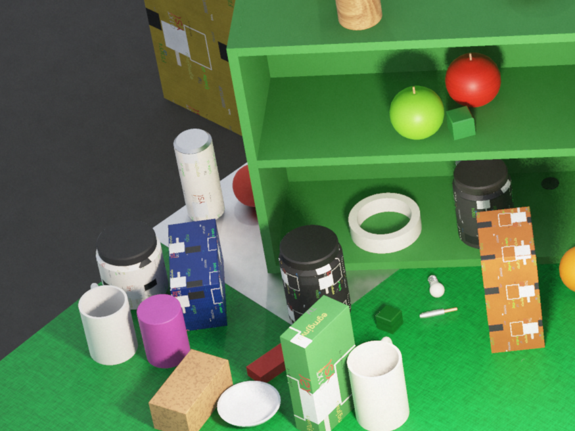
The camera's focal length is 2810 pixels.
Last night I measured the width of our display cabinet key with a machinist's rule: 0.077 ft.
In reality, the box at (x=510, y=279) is 0.2 ft wide.
